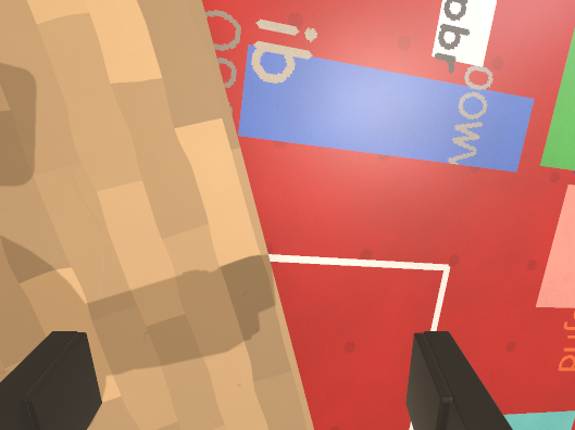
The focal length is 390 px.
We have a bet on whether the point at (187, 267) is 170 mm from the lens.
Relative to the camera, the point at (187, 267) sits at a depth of 125 mm.
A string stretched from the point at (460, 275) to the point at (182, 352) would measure 104 mm.
